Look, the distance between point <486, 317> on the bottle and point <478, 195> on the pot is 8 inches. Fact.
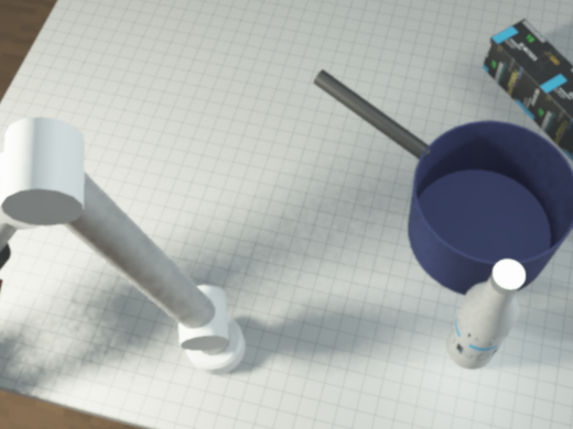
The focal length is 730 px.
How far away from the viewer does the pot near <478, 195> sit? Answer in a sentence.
The depth is 28 inches.
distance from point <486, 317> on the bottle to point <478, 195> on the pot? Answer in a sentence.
The stated value is 8 inches.
